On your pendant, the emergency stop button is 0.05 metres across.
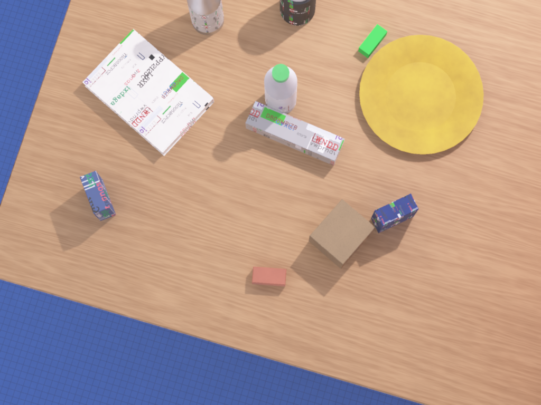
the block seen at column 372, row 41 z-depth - 2.08 metres
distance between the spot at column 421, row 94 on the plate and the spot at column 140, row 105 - 0.52 metres
